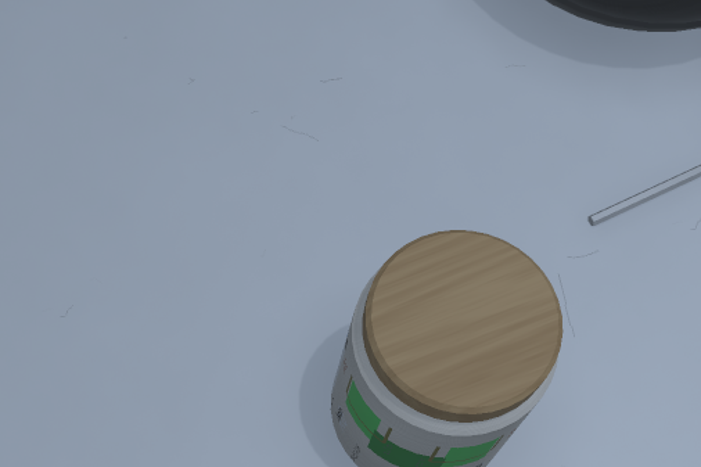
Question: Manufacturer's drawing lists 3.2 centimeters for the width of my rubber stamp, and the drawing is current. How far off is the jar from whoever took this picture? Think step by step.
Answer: True span ~ 7.7 cm
Endpoints: (361, 295), (520, 423)
Span in the image = sqrt((520 - 361)**2 + (423 - 295)**2) = 204 px
Focal length ~ 1320 px
Depth = focal length * true span / span in the image = 1320 * 7.7 / 204 = 49.8 cm
